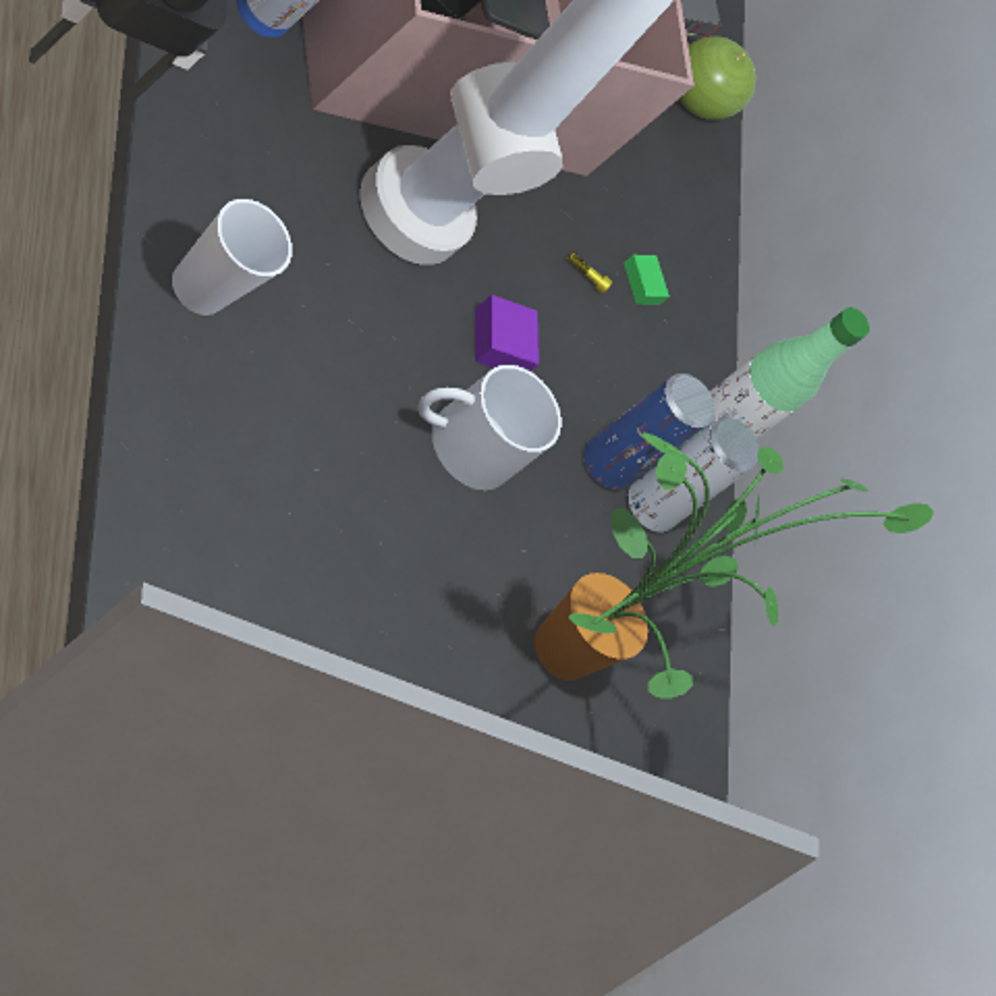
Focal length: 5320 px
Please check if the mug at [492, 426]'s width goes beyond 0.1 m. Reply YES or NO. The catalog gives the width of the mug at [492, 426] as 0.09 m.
NO
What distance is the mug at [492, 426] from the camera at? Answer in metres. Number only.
3.65
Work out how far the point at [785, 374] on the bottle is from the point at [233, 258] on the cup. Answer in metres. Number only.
0.43
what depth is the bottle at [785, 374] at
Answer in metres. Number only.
3.75
